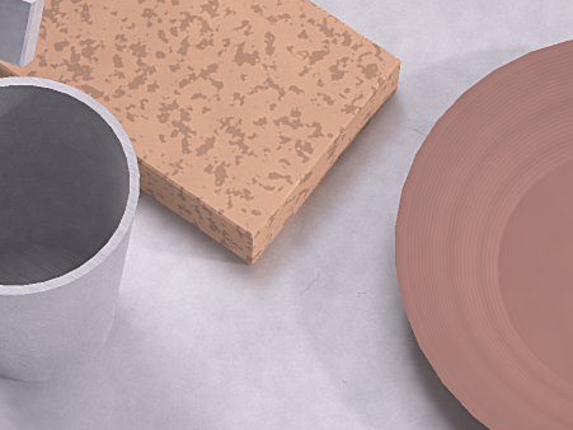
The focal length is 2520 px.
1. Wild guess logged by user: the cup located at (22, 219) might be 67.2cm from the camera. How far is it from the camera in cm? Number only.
86.9
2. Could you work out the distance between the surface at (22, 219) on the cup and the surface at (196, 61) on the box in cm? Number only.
8.5
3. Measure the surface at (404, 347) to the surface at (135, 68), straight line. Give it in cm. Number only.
13.7
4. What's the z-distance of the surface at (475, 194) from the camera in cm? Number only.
88.9
